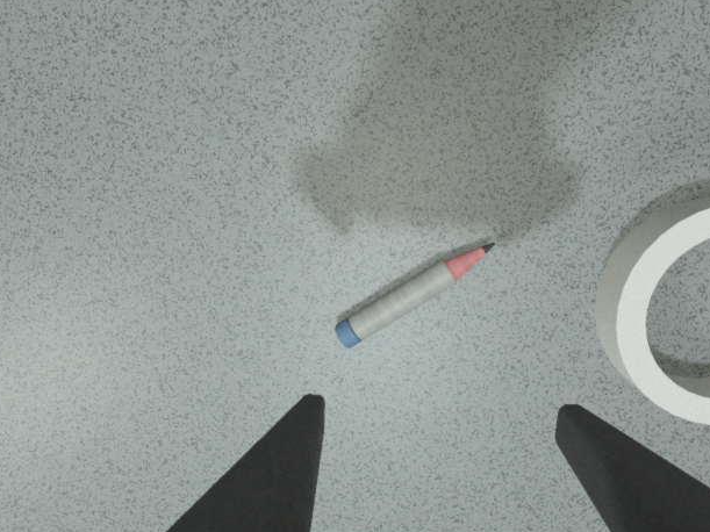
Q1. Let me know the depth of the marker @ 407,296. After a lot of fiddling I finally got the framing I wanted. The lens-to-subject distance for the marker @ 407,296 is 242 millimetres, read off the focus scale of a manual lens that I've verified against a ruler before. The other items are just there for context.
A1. 242 millimetres

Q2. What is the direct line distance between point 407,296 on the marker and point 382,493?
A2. 113 millimetres

